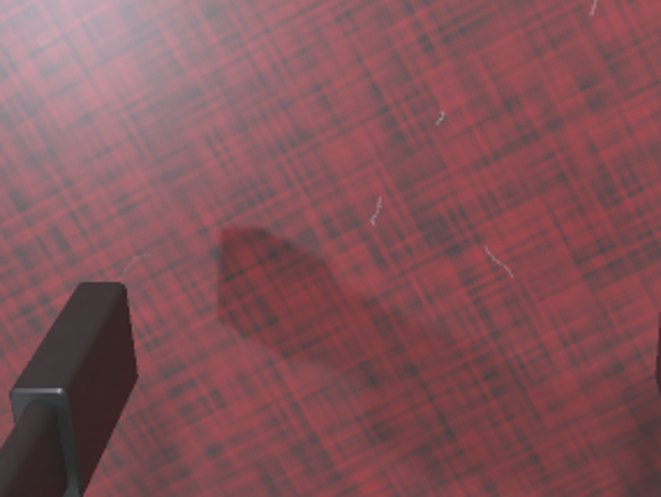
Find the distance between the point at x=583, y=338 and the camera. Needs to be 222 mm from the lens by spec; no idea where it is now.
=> 212 mm.
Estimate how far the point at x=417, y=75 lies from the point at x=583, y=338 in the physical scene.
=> 62 mm.
